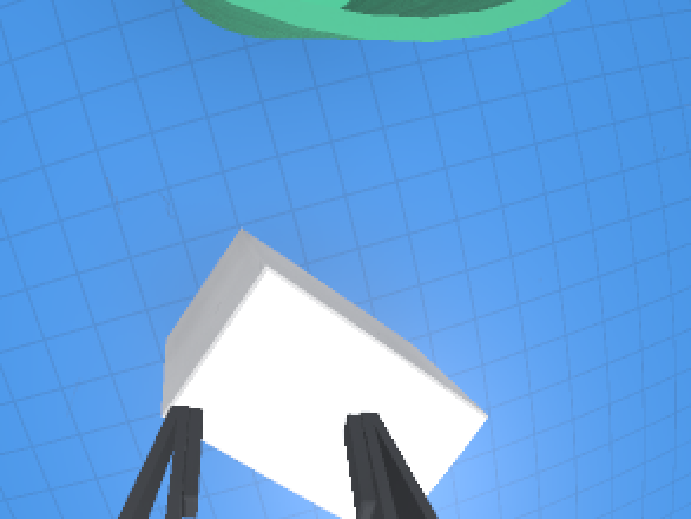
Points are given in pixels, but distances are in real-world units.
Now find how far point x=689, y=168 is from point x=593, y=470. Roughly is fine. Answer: 10 centimeters
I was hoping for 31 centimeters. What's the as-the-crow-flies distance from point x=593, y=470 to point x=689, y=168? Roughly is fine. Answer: 10 centimeters
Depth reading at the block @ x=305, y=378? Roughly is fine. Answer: 13 centimeters
